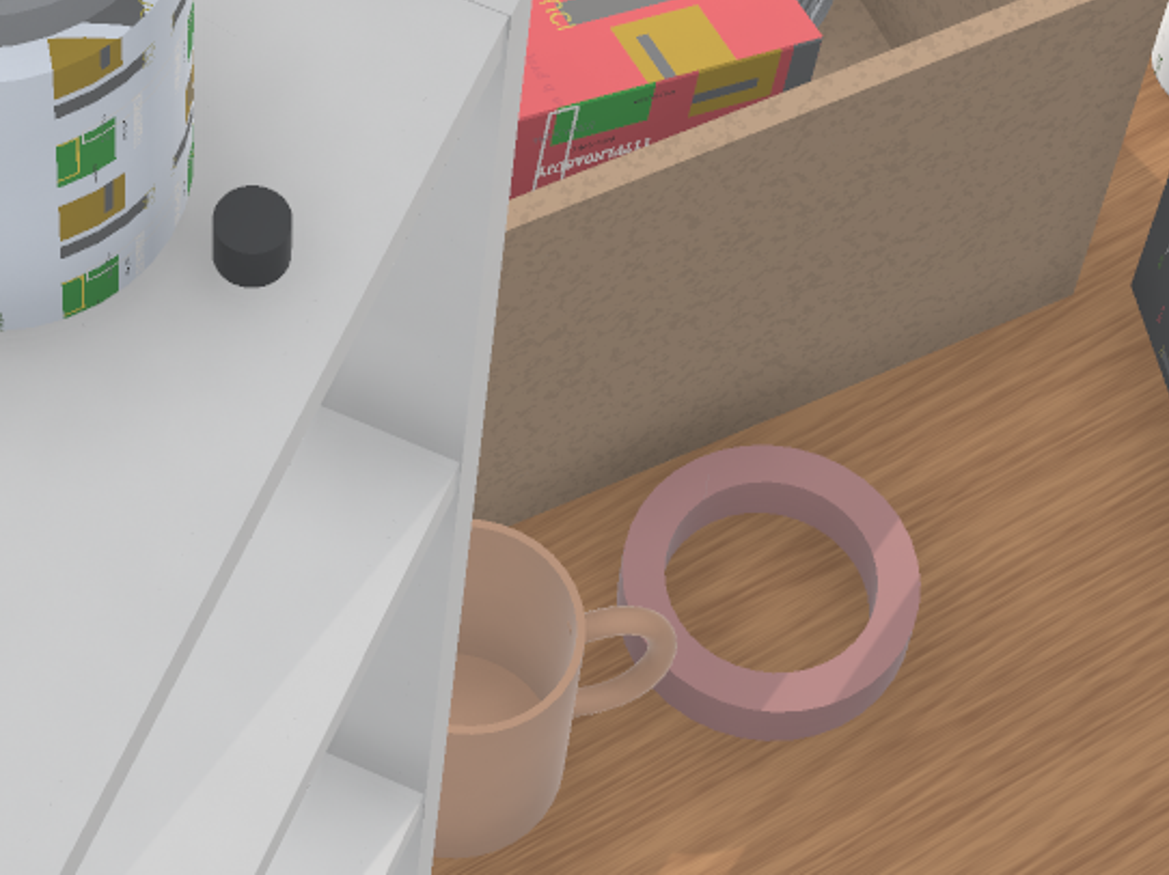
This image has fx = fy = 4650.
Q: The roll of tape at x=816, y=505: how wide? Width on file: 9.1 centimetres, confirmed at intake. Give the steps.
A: Real size: about 9.1 cm, as given
No estimate is needed, so the answer is 9.1 cm.
